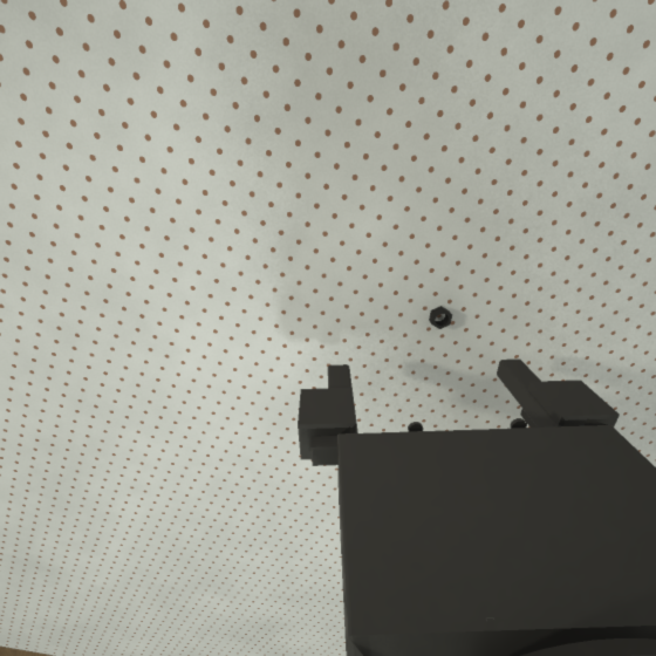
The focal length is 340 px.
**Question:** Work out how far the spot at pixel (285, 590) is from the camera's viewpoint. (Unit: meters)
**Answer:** 0.297

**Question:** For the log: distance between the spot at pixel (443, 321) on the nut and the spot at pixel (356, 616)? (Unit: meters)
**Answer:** 0.134

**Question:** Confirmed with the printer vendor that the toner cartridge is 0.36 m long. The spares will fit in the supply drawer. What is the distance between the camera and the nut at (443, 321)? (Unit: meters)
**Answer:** 0.172

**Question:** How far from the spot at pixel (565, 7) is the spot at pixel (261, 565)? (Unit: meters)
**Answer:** 0.371

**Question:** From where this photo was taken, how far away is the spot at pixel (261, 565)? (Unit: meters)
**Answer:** 0.277

